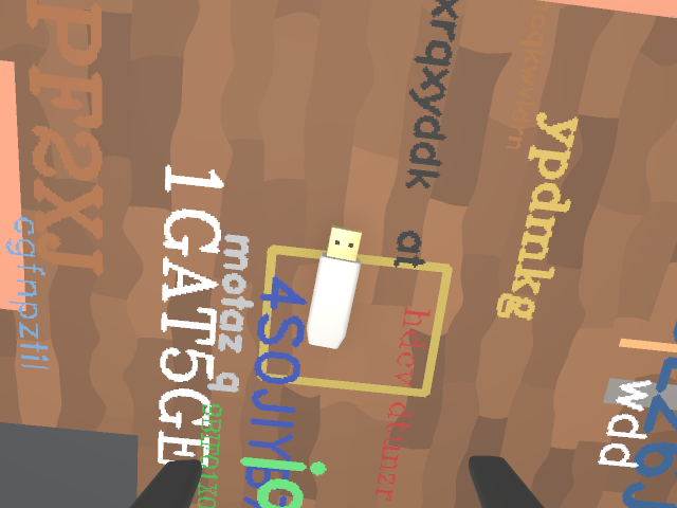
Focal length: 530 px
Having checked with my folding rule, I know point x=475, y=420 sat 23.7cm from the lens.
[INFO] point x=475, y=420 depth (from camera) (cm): 23.7
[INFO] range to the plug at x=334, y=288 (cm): 21.1
